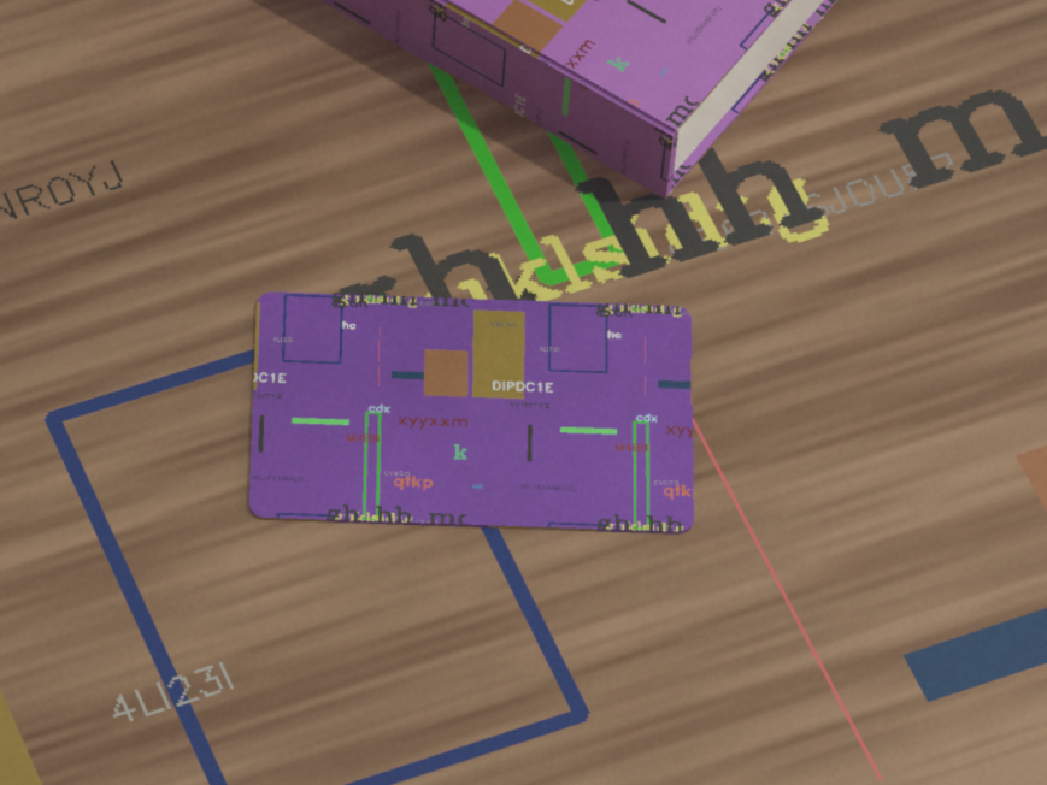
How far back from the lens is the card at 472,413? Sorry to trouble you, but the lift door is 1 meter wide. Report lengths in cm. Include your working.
Physical span ≈ 8.6 cm
Edge pixels: (253, 405), (692, 420)
Span in the image = √((692 - 253)² + (420 - 405)²) = 439 px
Focal length ≈ 6410 px
Depth = focal length · physical span / span in the image = 6410 · 8.6 / 439 = 125.6 cm
